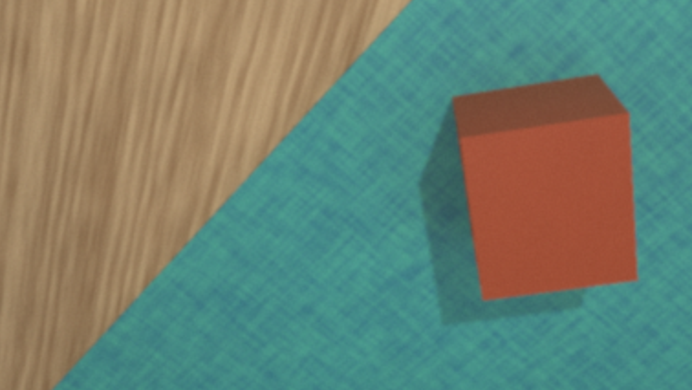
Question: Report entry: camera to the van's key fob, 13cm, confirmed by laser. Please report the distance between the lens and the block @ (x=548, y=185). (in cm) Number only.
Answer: 21.6

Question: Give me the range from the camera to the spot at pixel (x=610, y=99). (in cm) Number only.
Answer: 21.7

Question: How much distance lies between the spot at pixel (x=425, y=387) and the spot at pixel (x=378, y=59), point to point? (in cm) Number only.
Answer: 12.7

